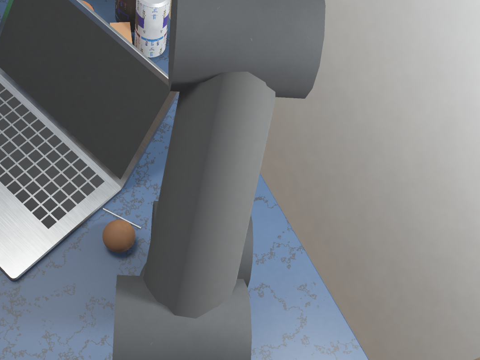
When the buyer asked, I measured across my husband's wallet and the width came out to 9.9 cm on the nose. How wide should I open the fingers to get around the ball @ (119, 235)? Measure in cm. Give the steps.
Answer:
Distance from the camera ≈ 95.8 cm
Opposite edges: (107, 247), (130, 224)
Size in the image = √((130 − 107)² + (247 − 224)²) = 33 px
Focal length ≈ 680 px
Actual size = distance from the camera × size in the image / focal length = 95.8 × 33 / 680 = 4.6 cm
